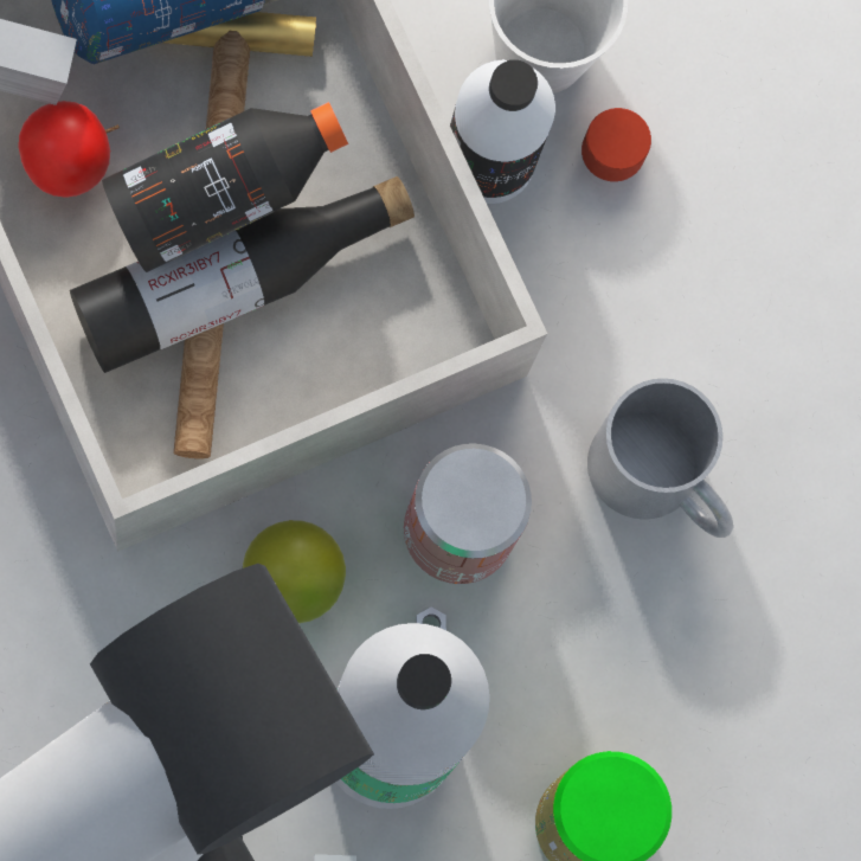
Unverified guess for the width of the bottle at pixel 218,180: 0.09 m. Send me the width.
In reality, the bottle at pixel 218,180 is 0.07 m wide.
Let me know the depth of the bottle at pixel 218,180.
The bottle at pixel 218,180 has a depth from the camera of 2.03 m.
